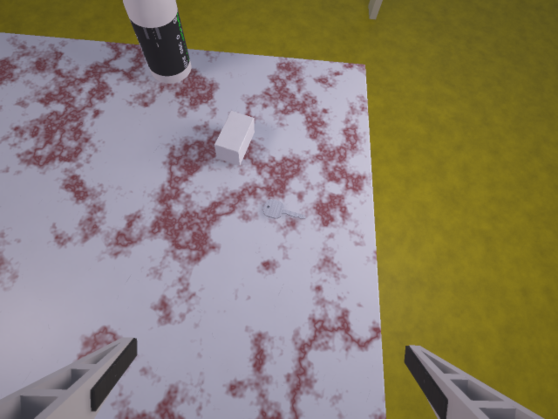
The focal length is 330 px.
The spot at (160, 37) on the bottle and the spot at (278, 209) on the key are 28 cm apart.
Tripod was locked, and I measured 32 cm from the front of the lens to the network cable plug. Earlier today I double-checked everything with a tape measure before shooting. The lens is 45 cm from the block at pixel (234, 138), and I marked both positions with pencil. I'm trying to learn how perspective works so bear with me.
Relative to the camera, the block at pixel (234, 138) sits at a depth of 45 cm.
